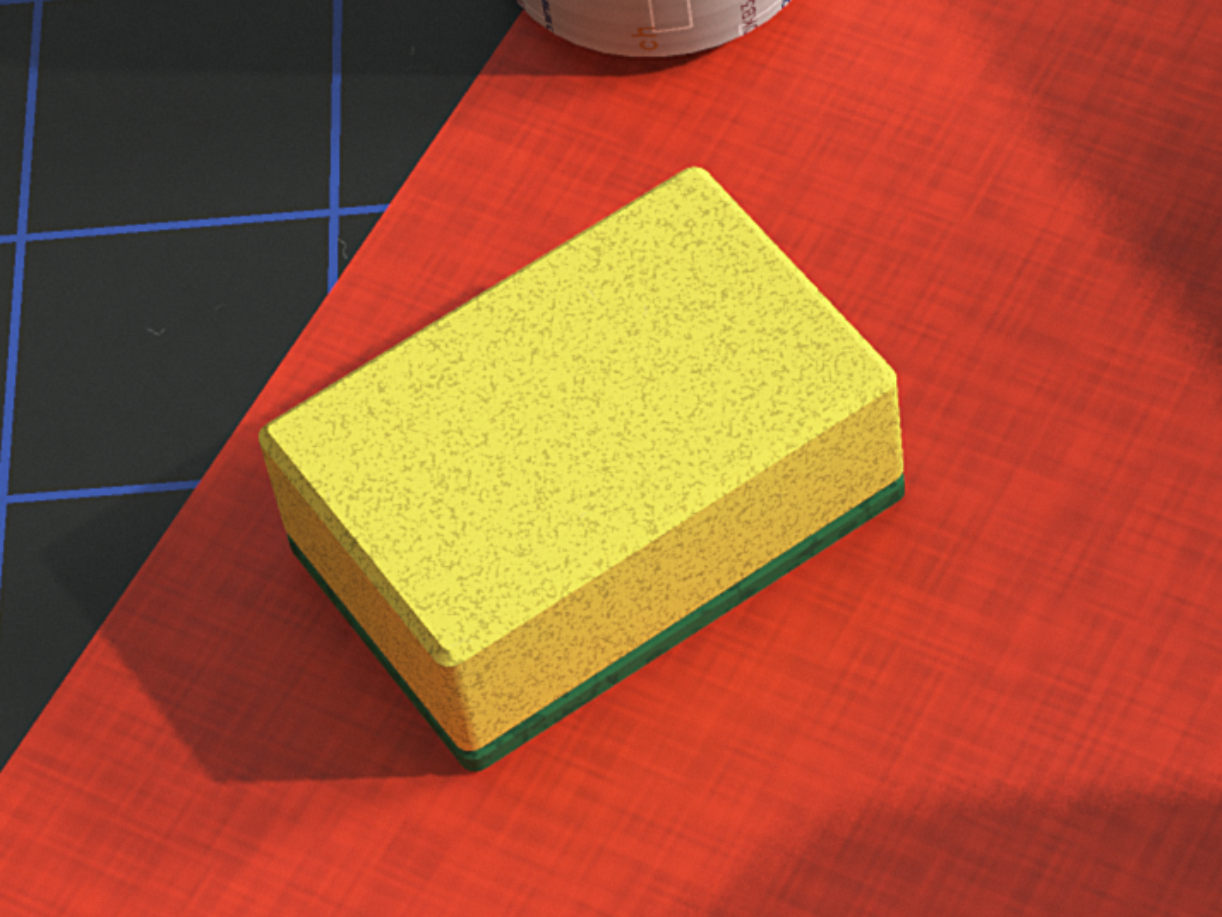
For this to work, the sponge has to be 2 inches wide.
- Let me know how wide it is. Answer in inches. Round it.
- The width across the sponge works out to 3 inches.
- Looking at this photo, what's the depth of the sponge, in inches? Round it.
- The distance between the lens and the sponge is 28 inches.
